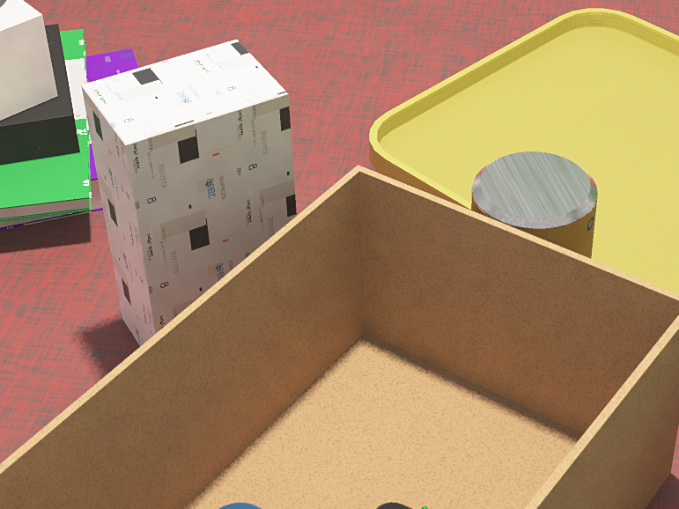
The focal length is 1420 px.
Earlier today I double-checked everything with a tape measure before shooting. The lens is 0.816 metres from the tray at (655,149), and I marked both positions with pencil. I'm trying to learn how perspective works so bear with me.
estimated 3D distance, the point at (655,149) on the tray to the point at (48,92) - 0.343 metres
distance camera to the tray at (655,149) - 0.816 metres
